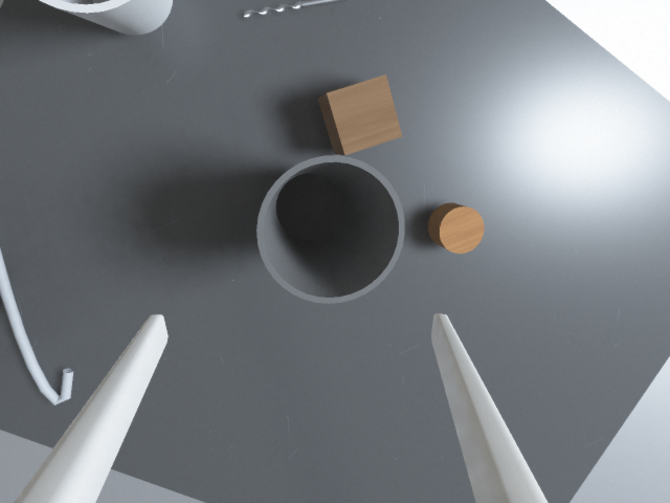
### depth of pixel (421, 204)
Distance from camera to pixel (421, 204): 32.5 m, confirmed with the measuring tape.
I think there's been a mix-up: it looks like 32.5 centimeters, not 32.5 m.

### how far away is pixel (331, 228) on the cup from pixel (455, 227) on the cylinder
8.1 centimeters

